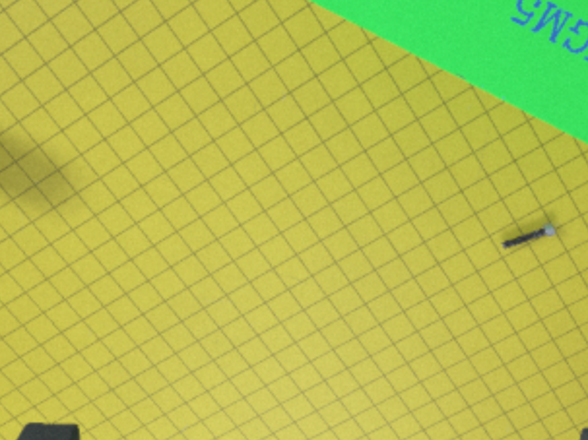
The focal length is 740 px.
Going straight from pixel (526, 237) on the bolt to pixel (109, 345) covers 15.7 centimeters.
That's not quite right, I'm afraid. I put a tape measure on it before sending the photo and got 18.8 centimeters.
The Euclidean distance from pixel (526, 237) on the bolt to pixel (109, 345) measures 18.8 centimeters.
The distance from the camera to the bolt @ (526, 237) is 30.7 centimeters.
